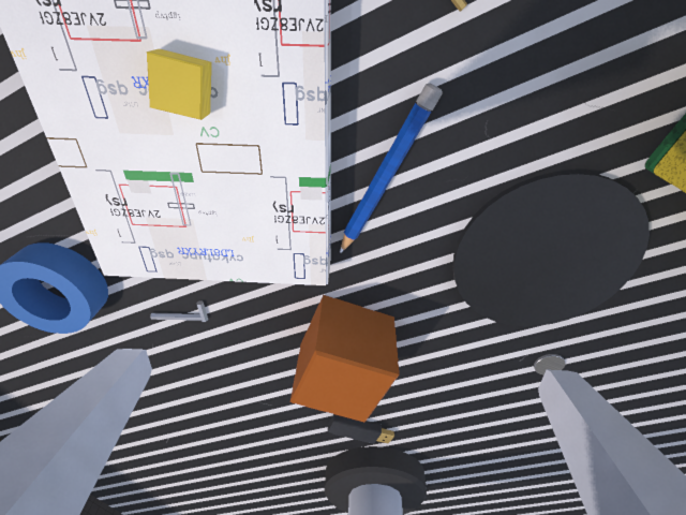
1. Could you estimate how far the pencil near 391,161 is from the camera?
Around 175 millimetres.
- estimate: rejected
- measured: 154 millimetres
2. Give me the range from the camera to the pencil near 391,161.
154 millimetres, going by the figure you gave.
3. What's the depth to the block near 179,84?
The depth is 123 millimetres.
